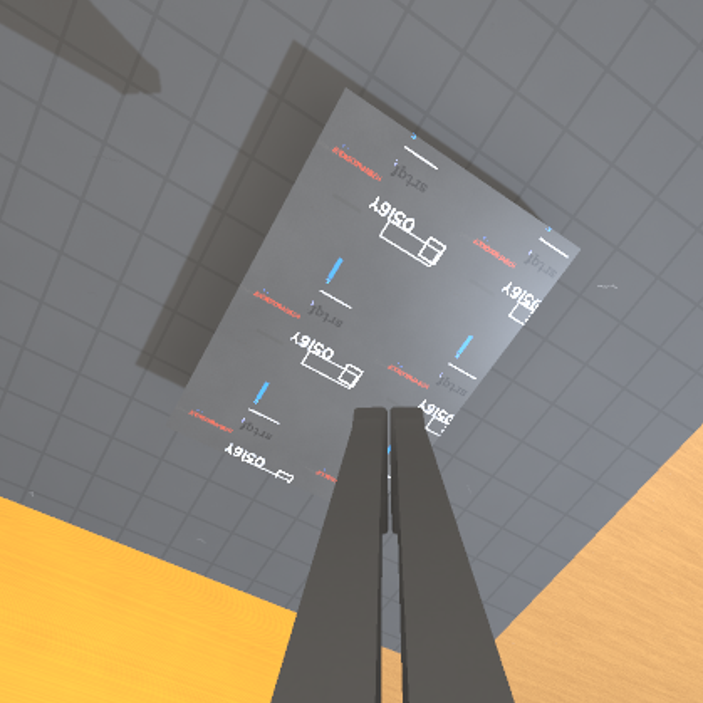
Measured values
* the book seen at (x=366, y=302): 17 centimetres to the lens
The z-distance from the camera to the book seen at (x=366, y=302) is 17 centimetres.
